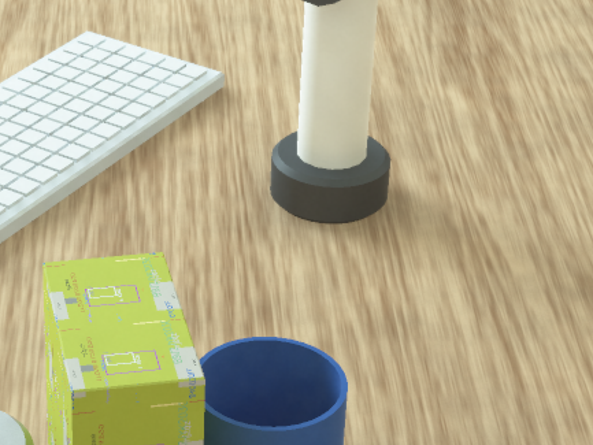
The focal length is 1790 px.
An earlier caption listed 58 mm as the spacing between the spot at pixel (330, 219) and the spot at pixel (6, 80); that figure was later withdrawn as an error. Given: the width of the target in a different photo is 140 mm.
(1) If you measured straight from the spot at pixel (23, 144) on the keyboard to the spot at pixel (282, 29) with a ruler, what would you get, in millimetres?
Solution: 300 mm
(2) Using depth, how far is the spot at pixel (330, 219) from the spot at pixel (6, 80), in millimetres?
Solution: 296 mm
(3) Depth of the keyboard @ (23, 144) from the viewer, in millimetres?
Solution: 1253 mm
